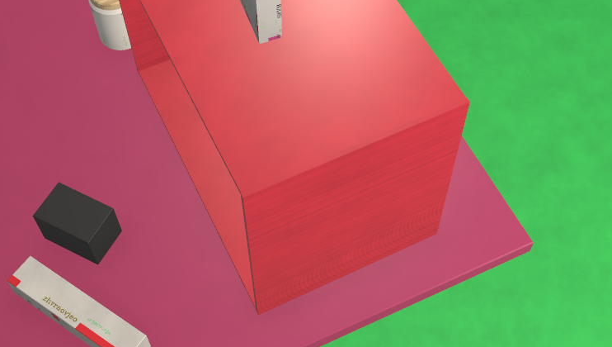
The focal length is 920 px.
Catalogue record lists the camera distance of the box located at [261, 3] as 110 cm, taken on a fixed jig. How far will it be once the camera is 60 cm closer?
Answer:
Going by the figure you gave, it's 50 cm.
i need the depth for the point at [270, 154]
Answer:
The depth is 107.6 cm.
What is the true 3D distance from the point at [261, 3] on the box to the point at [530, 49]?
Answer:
Straight line: 150.4 cm.
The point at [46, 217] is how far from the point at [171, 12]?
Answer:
It comes to 37.4 cm.
